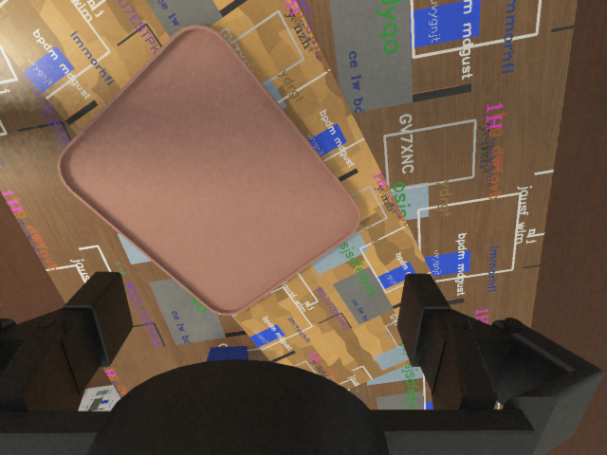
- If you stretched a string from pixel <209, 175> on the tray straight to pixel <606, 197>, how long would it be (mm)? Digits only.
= 1646
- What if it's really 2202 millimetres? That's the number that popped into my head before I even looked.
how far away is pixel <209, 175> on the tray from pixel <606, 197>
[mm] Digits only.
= 1646
